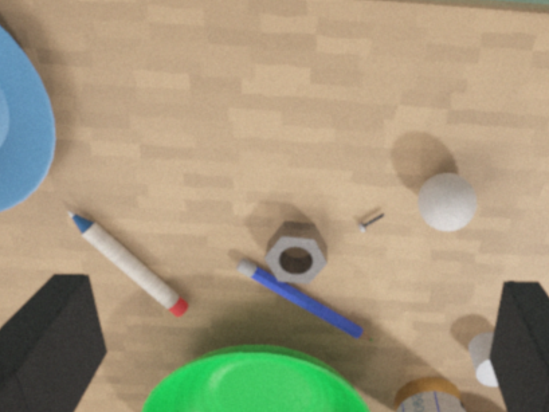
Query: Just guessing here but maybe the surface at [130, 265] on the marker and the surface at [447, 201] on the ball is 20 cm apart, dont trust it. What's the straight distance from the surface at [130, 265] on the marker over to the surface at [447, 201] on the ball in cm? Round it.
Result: approx 23 cm
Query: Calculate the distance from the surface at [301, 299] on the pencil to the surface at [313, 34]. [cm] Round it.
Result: It's about 20 cm.
